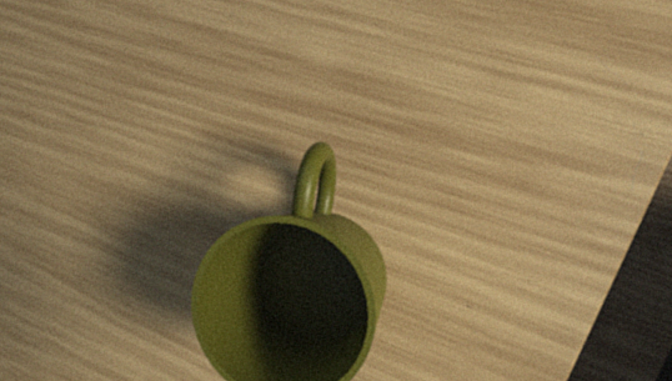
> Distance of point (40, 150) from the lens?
About 322 mm.
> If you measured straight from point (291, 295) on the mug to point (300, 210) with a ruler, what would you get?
About 98 mm.
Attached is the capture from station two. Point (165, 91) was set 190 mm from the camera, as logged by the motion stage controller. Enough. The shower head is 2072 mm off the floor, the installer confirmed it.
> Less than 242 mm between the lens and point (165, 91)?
Yes.
